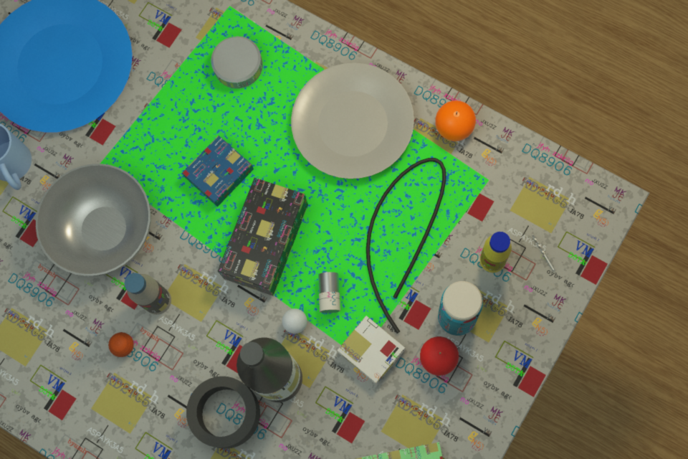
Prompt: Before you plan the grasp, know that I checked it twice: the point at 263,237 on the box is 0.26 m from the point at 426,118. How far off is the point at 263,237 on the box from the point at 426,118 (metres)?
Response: 0.26

